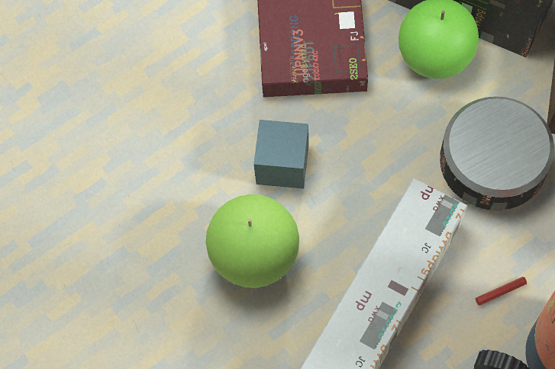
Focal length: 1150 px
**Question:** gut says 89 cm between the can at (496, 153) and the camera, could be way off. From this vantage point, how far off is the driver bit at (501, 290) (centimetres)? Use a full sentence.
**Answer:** In camera coordinates, the driver bit at (501, 290) has a depth of 86.9 cm.

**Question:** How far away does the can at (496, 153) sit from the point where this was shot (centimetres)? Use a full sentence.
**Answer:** The distance between the lens and the can at (496, 153) is 87.5 cm.

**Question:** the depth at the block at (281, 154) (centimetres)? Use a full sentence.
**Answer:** The z-distance from the camera to the block at (281, 154) is 87.2 cm.

